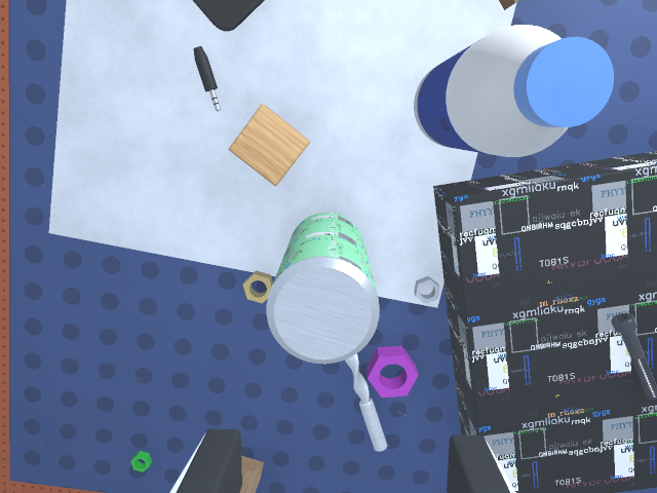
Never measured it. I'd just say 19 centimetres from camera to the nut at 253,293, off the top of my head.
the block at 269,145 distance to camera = 33 centimetres
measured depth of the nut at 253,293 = 37 centimetres
